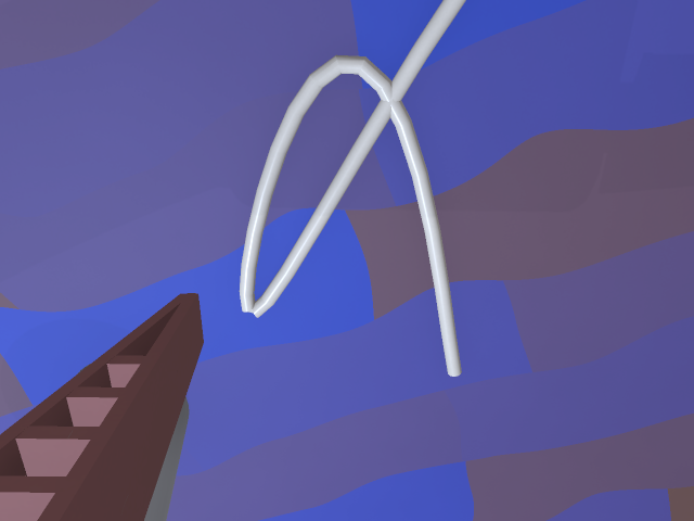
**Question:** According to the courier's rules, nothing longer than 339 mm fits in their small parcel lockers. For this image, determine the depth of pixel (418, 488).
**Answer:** Close to 239 mm.

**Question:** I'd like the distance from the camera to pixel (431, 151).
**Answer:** 174 mm from the camera.

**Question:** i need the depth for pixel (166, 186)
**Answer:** About 179 mm from the camera.

